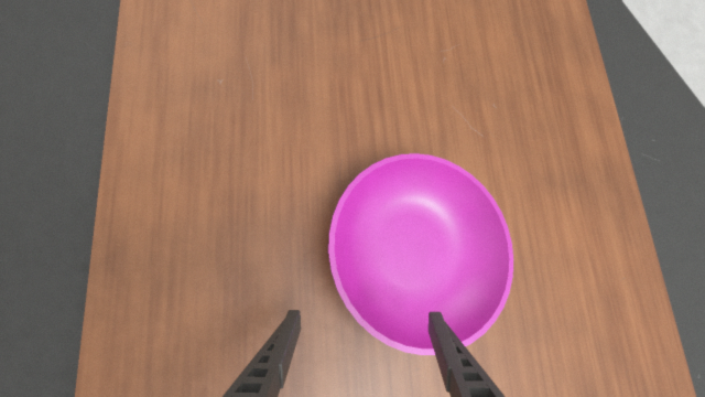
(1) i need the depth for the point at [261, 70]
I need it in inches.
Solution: 9in
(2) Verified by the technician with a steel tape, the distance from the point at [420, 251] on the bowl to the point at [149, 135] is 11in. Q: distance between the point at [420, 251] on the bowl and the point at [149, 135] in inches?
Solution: 11in
